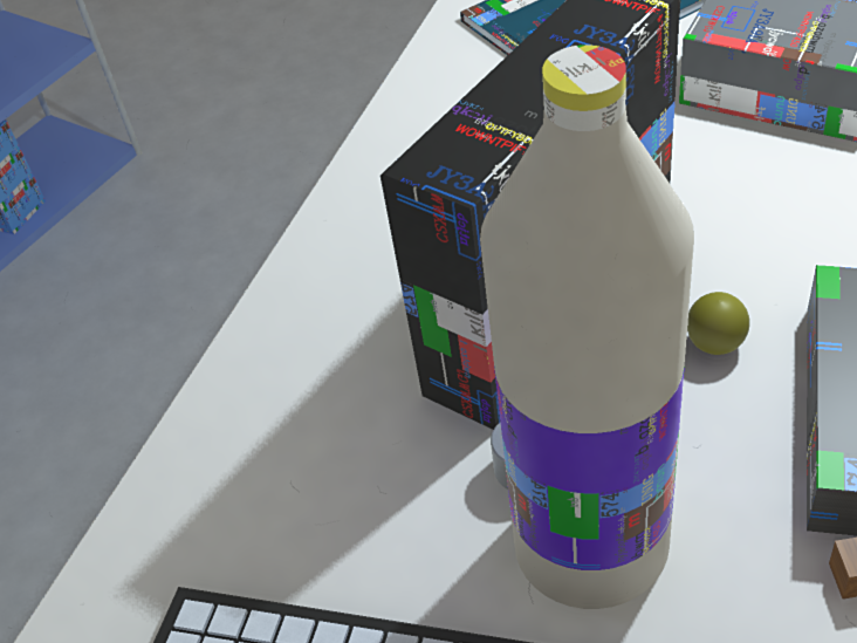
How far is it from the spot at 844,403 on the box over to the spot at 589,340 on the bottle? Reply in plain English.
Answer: The vector from the spot at 844,403 on the box to the spot at 589,340 on the bottle has a length of 25 centimeters.
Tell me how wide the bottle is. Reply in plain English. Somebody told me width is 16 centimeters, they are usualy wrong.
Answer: Width-wise, the bottle comes in at 8.3 centimeters.
